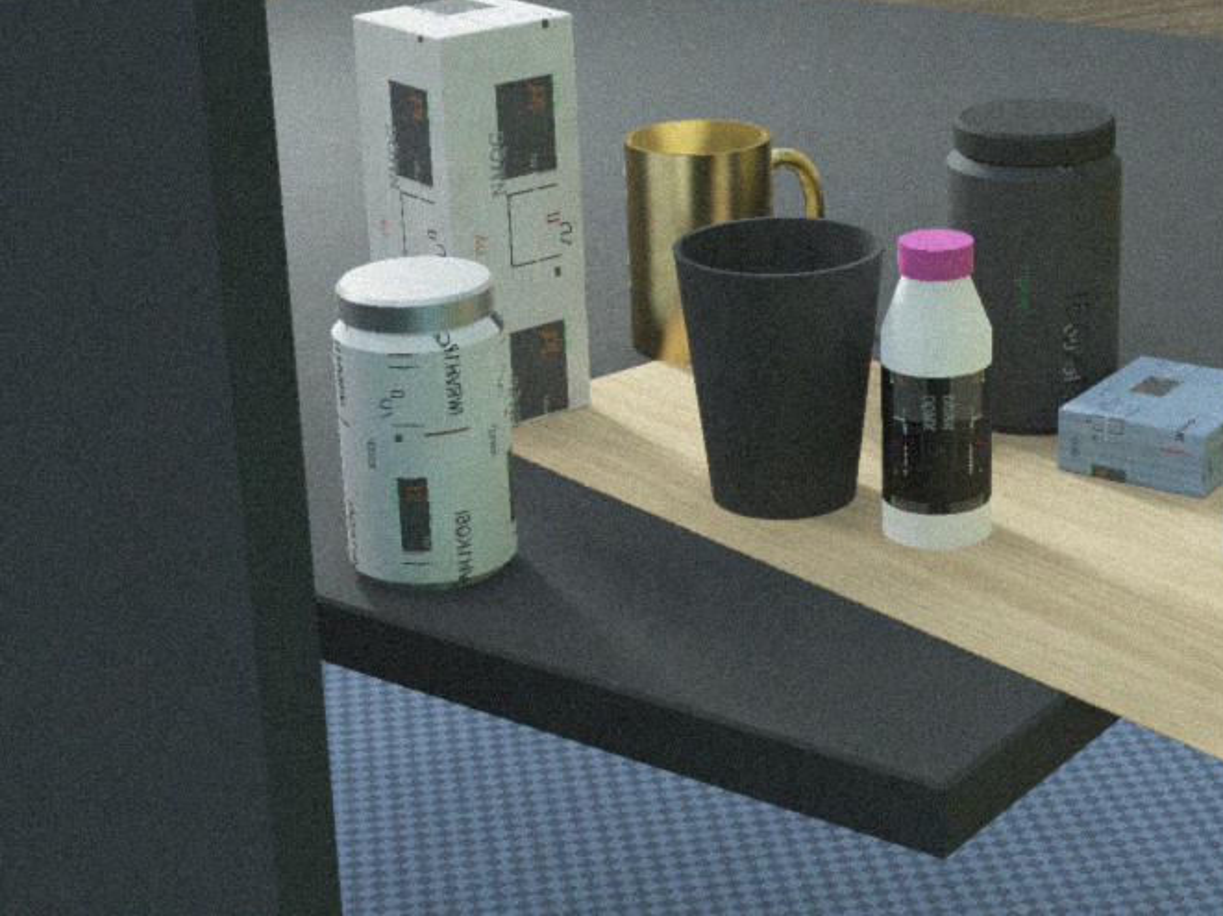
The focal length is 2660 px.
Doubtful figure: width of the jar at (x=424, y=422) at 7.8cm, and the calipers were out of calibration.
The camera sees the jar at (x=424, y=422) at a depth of 103.8cm.
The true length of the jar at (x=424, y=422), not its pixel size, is 13.3cm.
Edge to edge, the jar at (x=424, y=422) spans 6.6cm.
